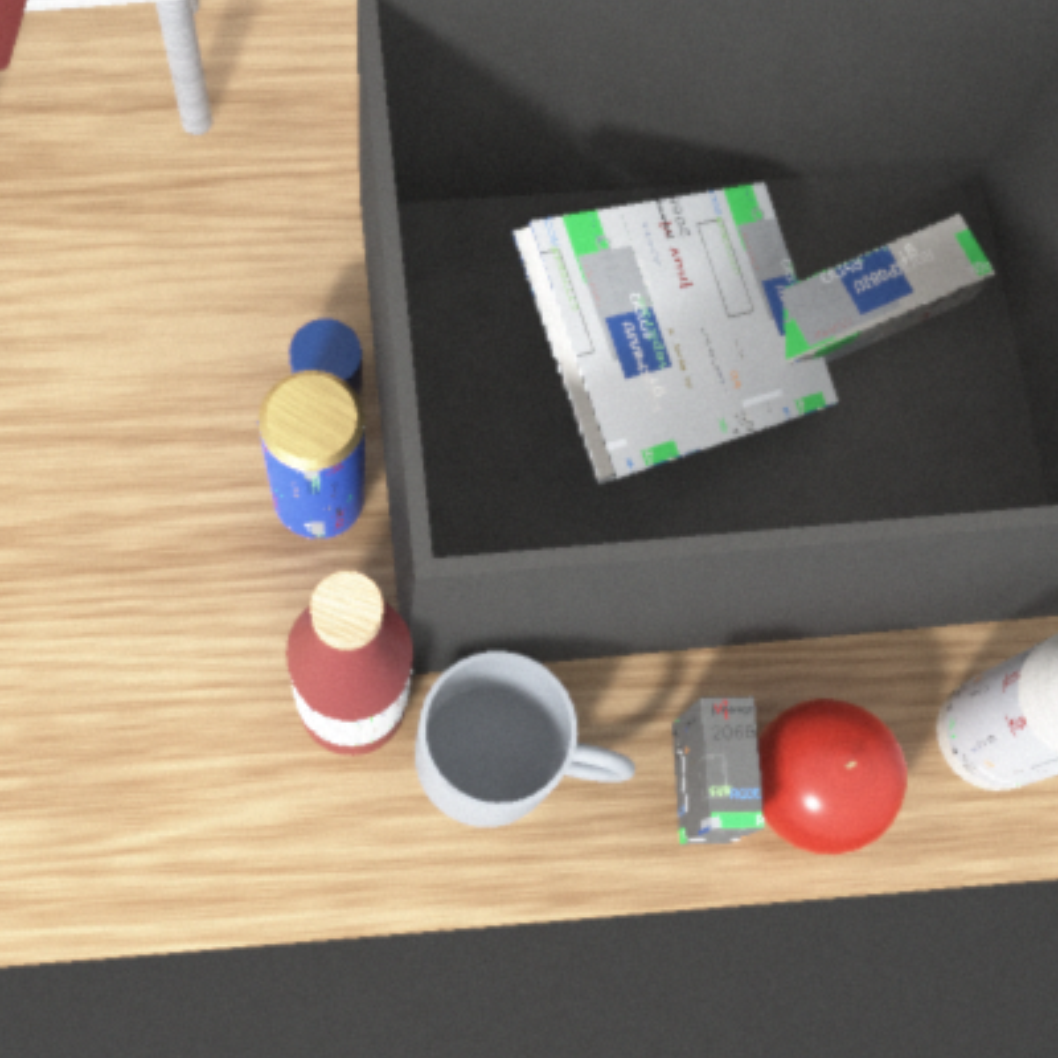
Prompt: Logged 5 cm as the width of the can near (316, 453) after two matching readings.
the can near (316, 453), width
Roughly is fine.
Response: 5 cm.

